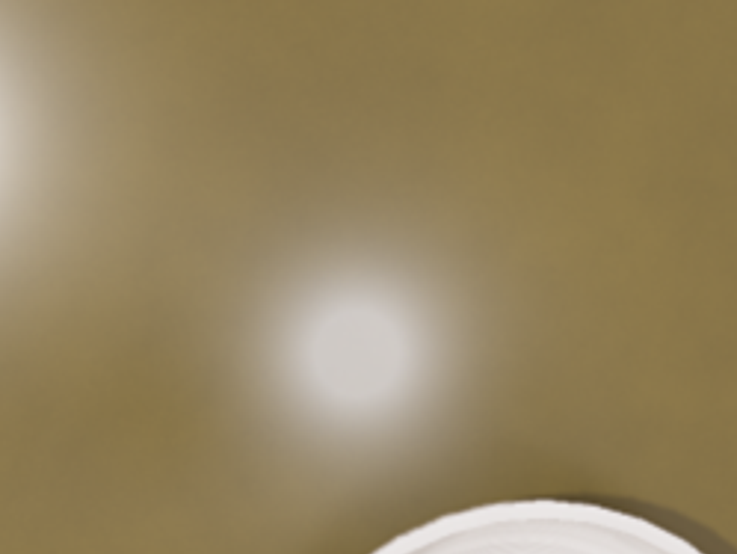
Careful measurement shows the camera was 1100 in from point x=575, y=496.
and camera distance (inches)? That 1100 in doesn't fit this picture. I'd estimate 9 in.
